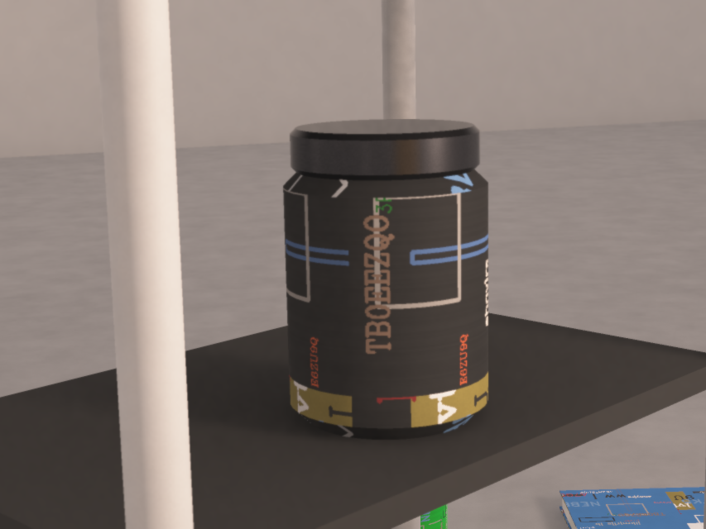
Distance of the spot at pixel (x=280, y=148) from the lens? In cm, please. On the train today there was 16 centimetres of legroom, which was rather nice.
329.3cm
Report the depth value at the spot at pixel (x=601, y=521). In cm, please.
77.3cm
